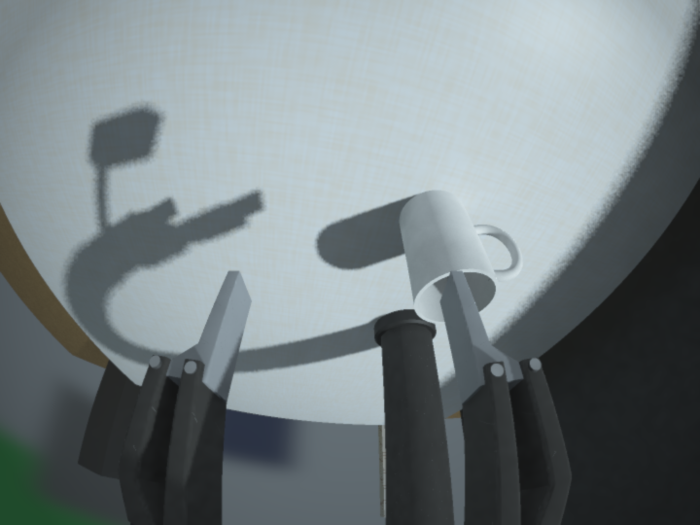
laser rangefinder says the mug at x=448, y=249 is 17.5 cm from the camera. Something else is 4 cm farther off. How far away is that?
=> 21.5 cm
